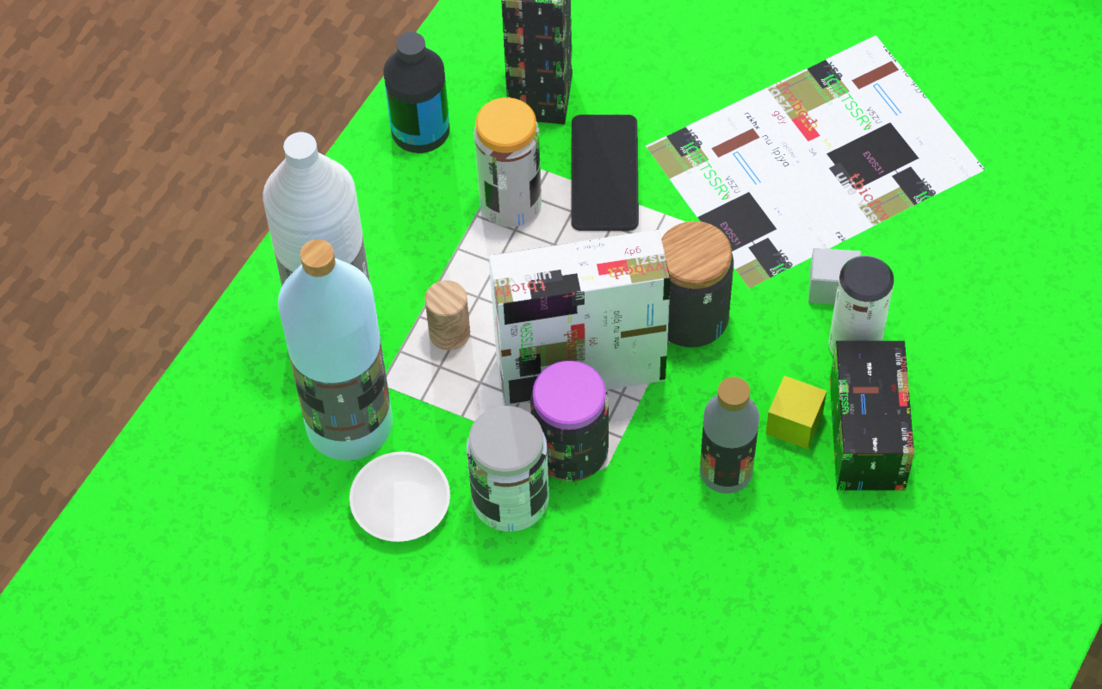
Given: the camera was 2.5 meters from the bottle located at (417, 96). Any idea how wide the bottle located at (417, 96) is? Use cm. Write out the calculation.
Depth ≈ 250.0 cm (as stated)
Endpoints: (387, 96), (446, 88)
Size in pixels = √((446 - 387)² + (96 - 88)²) = 60 px
Focal length ≈ 2350 px
Actual size = depth · size in pixels / focal length = 250.0 · 60 / 2350 = 6.4 cm
